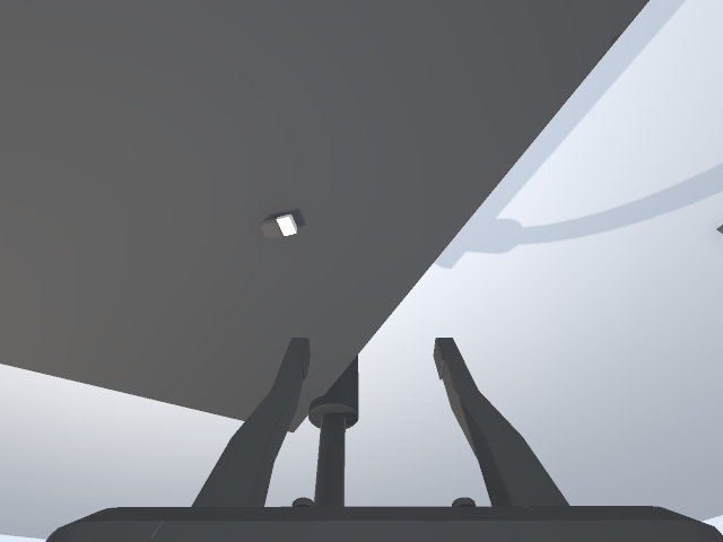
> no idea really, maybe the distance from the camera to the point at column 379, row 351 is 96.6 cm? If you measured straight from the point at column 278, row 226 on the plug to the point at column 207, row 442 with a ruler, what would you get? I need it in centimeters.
210.6 cm
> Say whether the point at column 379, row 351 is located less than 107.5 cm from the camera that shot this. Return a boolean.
false
